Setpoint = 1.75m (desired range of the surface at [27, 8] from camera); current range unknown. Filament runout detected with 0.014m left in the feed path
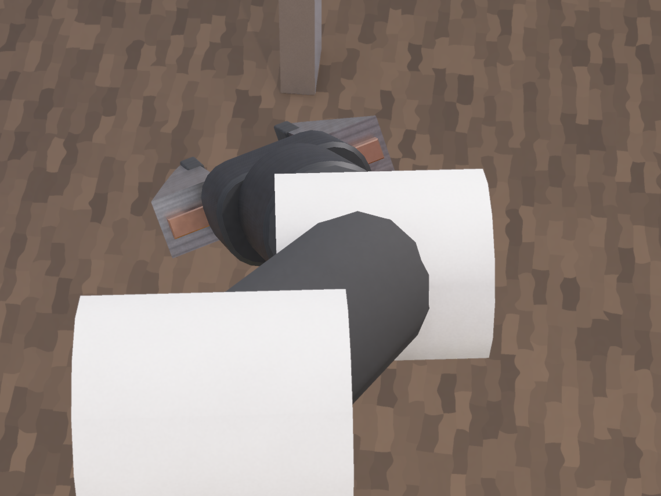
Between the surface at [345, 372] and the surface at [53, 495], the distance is 1.69m.
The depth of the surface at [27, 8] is 2.63m.
